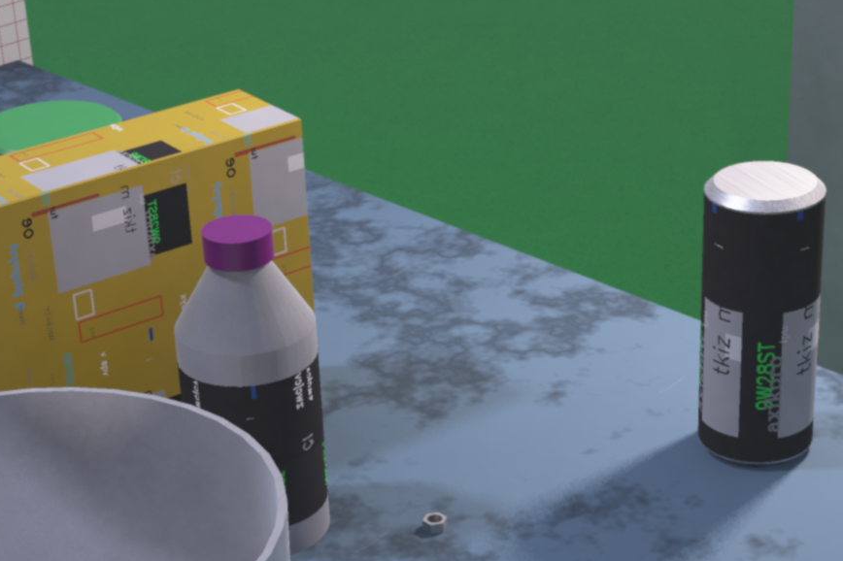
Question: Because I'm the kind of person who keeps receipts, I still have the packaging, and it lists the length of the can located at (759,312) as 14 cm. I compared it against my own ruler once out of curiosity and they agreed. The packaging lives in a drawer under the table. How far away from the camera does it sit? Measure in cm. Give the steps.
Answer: True span ≈ 14.0 cm (your figure)
Edges: (750, 466), (766, 161)
Span in the image = sqrt((766 - 750)^2 + (466 - 161)^2) = 305 px
Focal length ≈ 2060 px
Distance from the camera = focal length * true span / span in the image = 2060 * 14.0 / 305 = 94.6 cm
